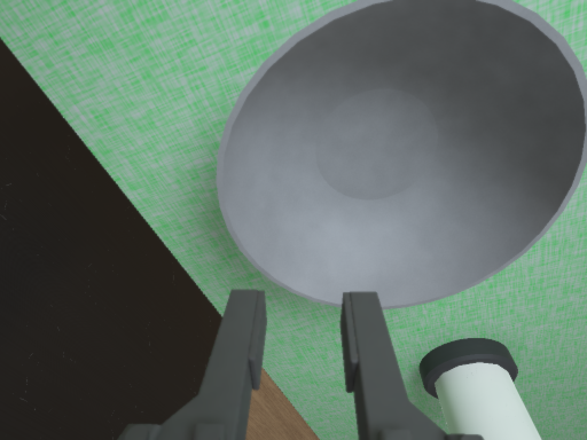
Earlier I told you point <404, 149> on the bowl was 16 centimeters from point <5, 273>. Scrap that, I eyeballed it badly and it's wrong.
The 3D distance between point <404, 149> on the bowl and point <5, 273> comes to 55 centimeters.
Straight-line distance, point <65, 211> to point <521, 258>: 66.3 centimeters.
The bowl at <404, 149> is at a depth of 21.6 centimeters.
